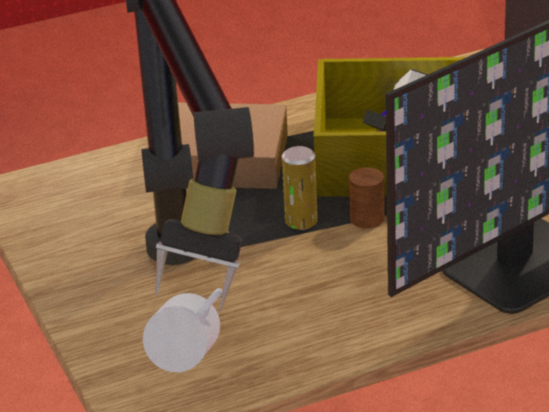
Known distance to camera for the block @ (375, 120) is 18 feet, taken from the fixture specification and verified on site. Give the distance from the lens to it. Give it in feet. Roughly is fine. 18 feet.
